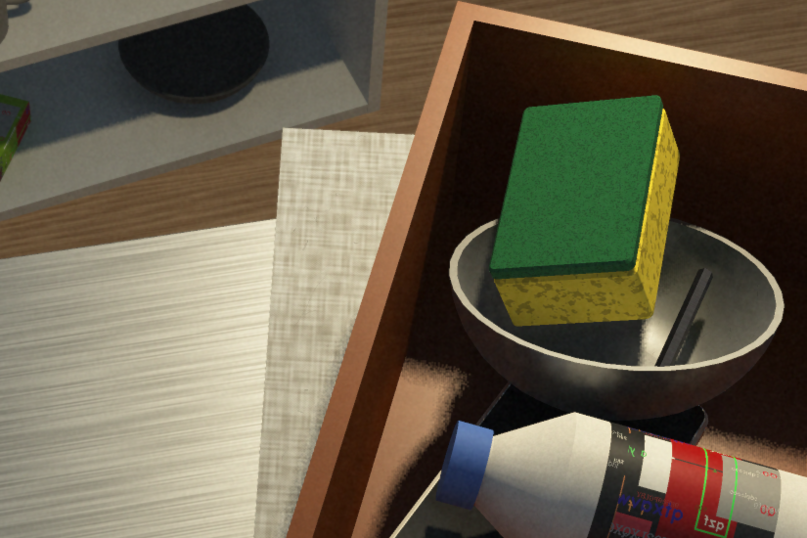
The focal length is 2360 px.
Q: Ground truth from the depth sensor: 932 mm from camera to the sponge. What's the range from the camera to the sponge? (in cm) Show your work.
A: Distance ≈ 93.2 cm (from the question)
So the depth is 93.2 cm.
